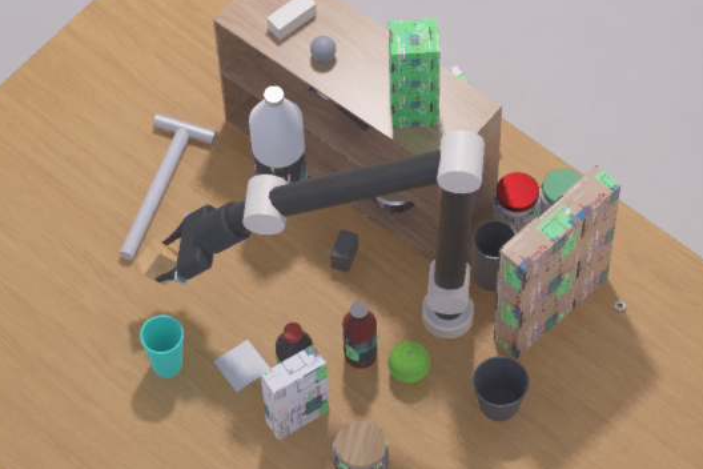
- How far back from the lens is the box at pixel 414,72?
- Approximately 3.89 m.
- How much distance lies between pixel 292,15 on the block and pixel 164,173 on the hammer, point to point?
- Approximately 0.41 m.
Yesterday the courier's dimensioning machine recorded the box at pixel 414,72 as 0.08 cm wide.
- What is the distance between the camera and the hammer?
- Approximately 4.32 m.
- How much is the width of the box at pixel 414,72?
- I think there's been a mix-up: it looks like 0.08 m, not 0.08 cm.
